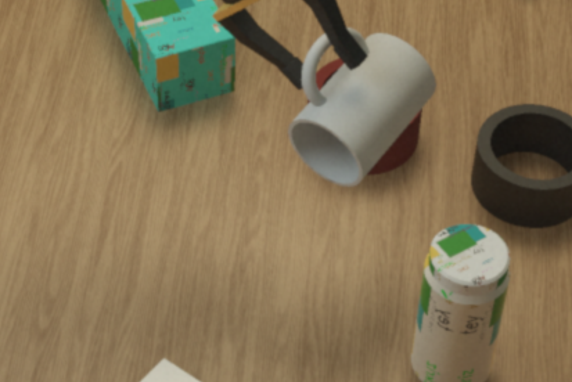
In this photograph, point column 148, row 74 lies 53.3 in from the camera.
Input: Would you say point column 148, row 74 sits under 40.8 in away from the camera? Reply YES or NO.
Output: NO
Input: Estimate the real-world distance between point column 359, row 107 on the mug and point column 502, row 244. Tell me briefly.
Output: I get 5.4 in.
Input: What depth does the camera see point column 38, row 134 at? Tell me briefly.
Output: That's 52.8 in.
